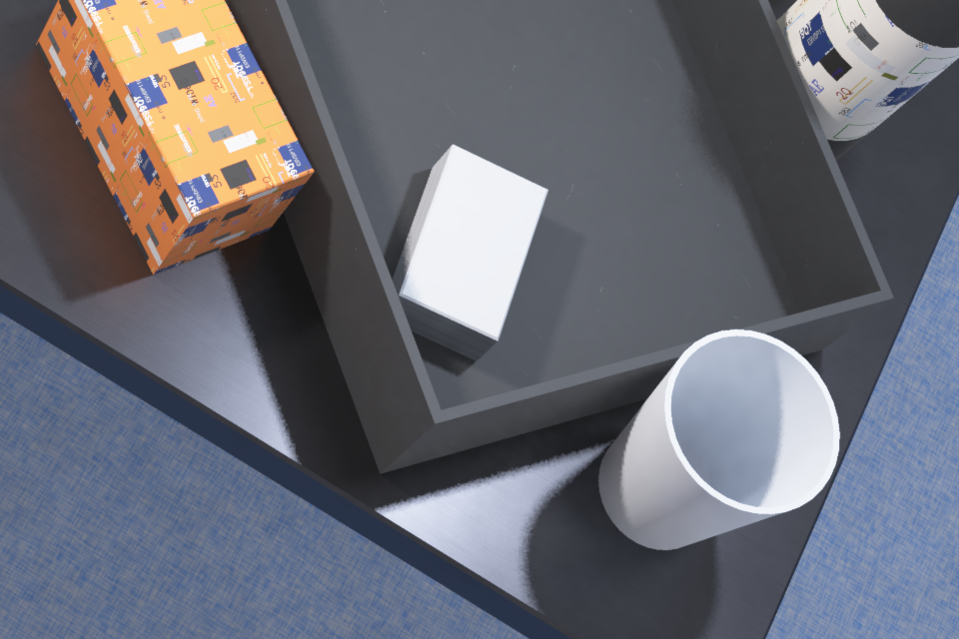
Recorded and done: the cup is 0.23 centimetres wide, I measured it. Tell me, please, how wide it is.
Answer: That 0.23 centimetres doesn't fit this picture. I'd estimate 8 centimetres.
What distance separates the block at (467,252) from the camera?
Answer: About 131 centimetres
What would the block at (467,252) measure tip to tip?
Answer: About 9 centimetres
